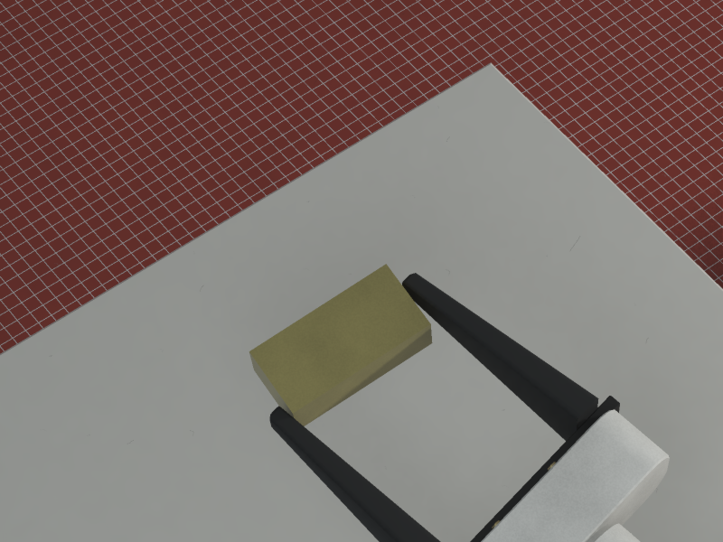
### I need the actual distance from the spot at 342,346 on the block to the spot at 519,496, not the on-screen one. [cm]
9.9 cm

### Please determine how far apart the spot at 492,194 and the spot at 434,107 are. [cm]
6.5 cm

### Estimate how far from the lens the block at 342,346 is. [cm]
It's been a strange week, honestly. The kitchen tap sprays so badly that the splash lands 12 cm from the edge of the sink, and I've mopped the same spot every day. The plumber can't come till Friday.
107.4 cm

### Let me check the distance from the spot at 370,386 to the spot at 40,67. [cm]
130.4 cm

